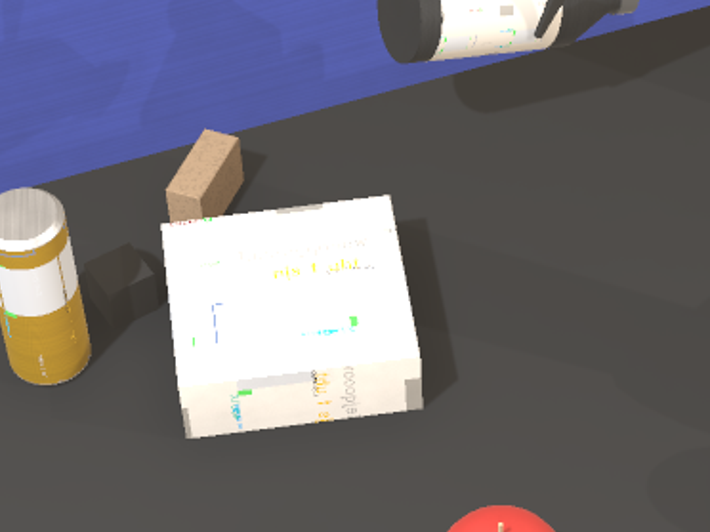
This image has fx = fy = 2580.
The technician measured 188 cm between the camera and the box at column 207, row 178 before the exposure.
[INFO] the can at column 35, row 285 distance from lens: 173 cm
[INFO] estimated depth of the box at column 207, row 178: 188 cm
